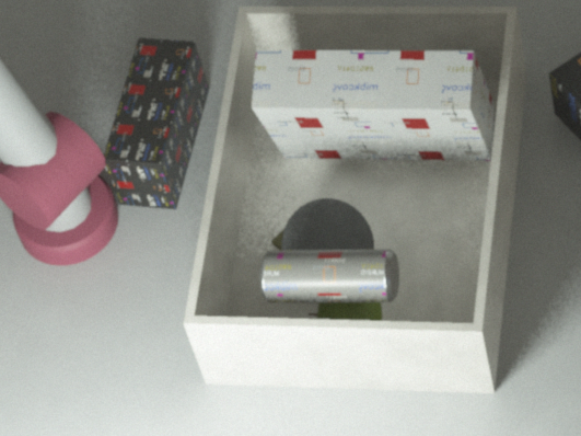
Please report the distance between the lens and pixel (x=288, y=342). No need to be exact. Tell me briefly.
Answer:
Close to 9ft.
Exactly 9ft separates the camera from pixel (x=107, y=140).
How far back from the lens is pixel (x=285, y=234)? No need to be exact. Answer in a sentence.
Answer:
It's 8ft away.
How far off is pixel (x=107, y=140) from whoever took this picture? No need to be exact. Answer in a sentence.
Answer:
It's 9ft.
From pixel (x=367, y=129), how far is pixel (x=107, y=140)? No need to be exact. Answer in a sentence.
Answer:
I get 1ft.
